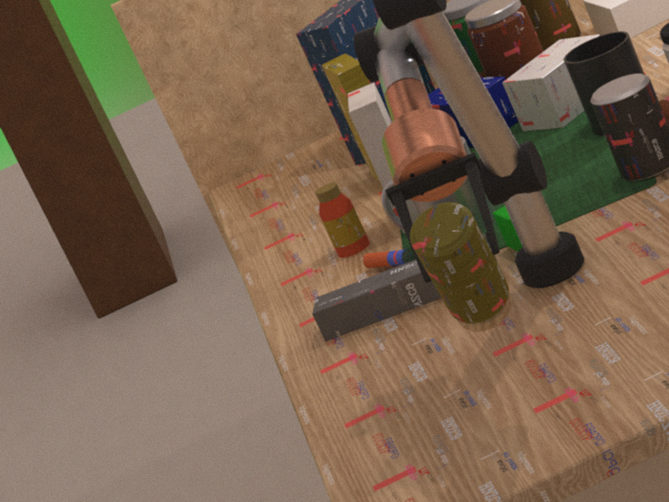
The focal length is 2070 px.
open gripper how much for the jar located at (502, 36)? That'd be about 0.09 m.
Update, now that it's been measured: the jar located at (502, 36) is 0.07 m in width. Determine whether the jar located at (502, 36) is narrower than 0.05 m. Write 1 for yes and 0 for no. 0
